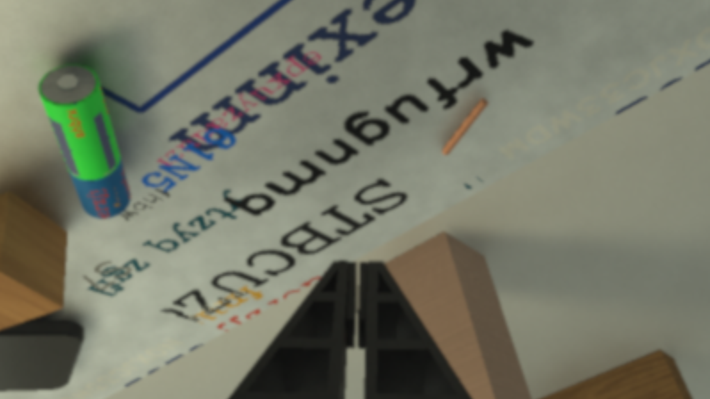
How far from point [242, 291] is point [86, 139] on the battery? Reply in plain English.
A straight line from point [86, 139] on the battery to point [242, 291] would be 16.3 centimetres long.
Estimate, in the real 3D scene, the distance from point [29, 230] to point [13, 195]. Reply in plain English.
As the crow flies, point [29, 230] to point [13, 195] is 1.5 centimetres.
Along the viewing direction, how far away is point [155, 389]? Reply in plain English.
Measured from the camera, point [155, 389] is 246.8 centimetres away.
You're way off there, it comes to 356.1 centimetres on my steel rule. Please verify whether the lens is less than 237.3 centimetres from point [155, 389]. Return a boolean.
false
